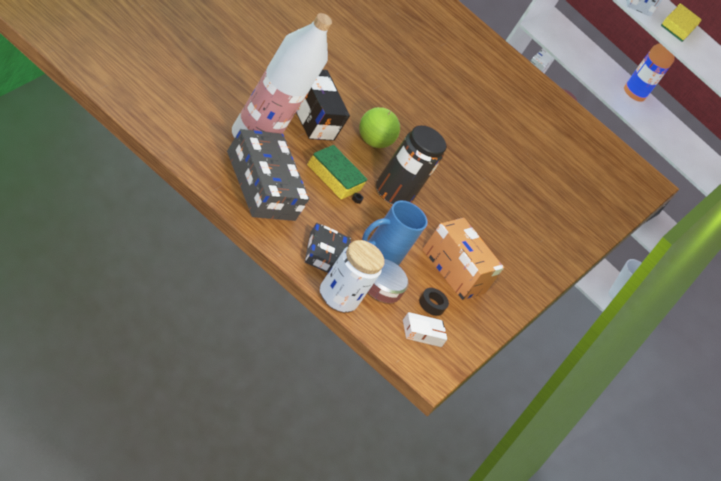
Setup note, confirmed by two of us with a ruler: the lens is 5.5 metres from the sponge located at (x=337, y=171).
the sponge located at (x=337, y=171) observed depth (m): 5.5
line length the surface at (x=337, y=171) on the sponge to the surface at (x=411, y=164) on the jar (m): 0.18
